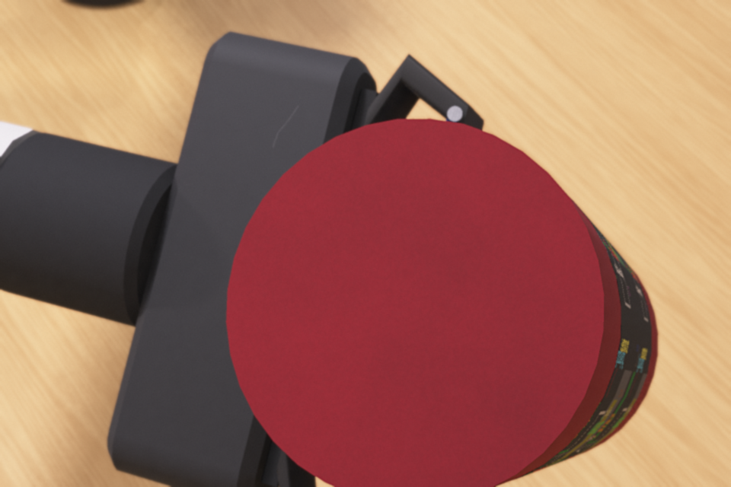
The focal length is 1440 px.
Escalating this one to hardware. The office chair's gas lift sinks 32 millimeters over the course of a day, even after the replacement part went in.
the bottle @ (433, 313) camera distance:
282 millimeters
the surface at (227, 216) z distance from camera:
437 millimeters
